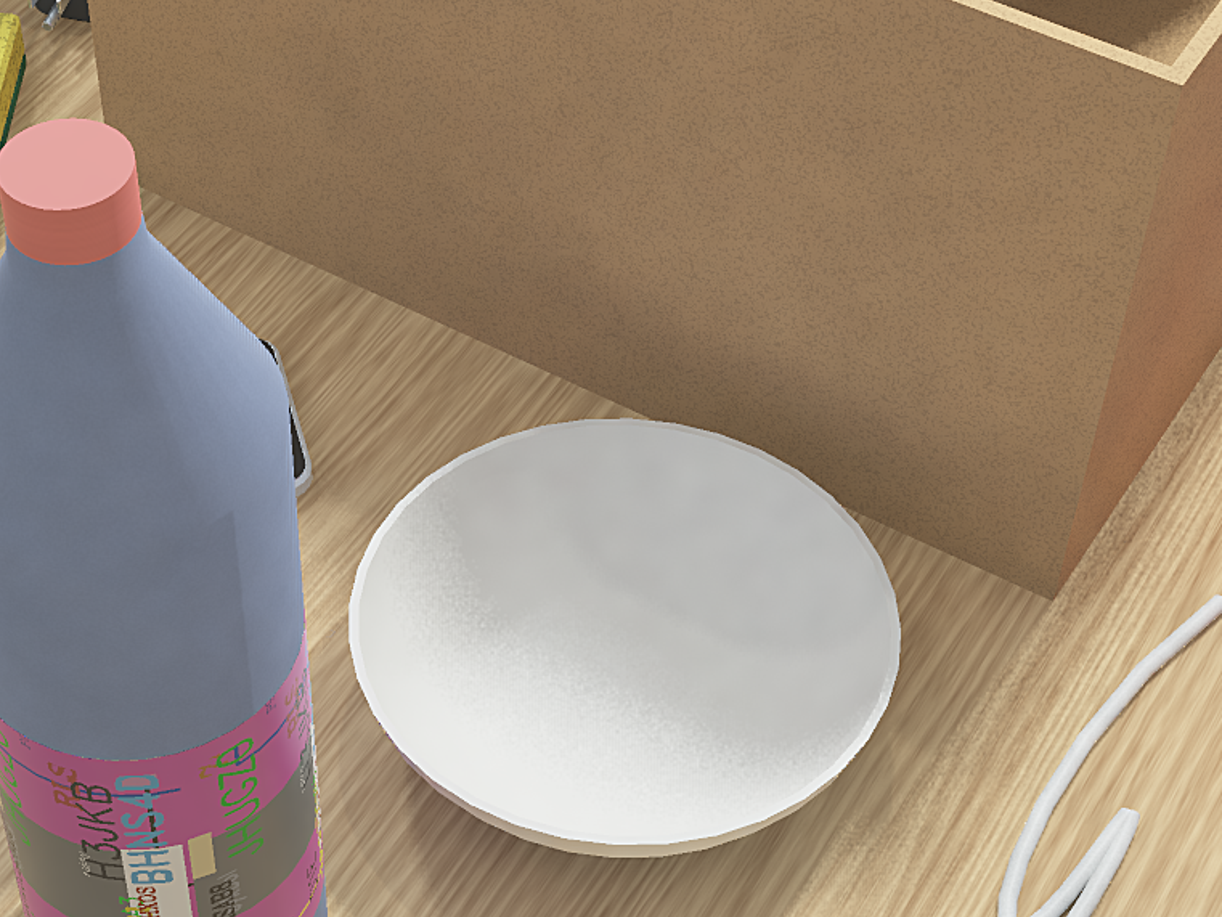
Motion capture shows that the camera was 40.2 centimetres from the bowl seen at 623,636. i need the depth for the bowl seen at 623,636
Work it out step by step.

Depth ≈ 40.2 cm (given)
Answer: 40.2 cm
